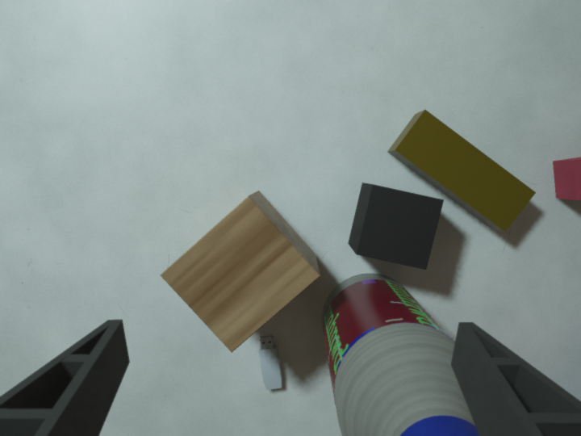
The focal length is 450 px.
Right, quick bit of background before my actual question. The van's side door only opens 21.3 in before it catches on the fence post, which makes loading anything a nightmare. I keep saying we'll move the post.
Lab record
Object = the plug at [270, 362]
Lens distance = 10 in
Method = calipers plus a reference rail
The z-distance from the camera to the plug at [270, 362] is 10 in.
